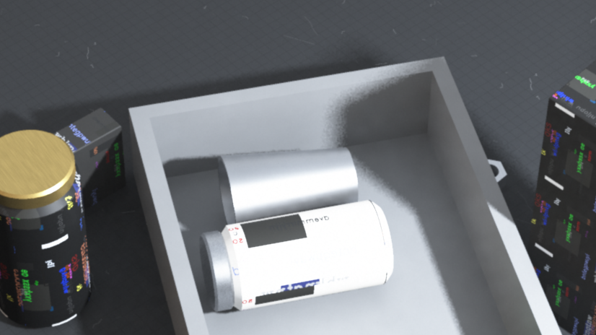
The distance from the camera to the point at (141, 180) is 1.6 metres.
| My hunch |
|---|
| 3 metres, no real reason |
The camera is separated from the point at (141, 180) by 1.6 metres.
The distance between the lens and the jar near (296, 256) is 1.52 metres.
